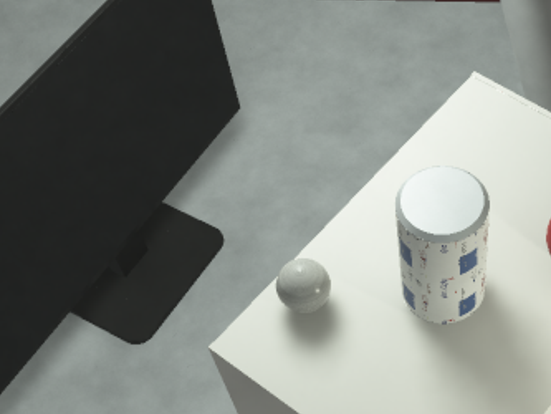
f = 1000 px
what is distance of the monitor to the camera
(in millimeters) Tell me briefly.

Measured from the camera, the monitor is 1255 mm away.

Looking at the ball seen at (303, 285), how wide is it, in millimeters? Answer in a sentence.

The span of the ball seen at (303, 285) from edge to edge is 40 mm.

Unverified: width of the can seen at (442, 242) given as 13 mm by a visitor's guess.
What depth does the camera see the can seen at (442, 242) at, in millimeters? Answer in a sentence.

In camera coordinates, the can seen at (442, 242) has a depth of 679 mm.

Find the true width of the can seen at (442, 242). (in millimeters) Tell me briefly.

In reality, the can seen at (442, 242) is 62 mm wide.

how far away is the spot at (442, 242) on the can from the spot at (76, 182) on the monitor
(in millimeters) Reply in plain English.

Straight-line distance, the spot at (76, 182) on the monitor to the spot at (442, 242) on the can: 736 mm.

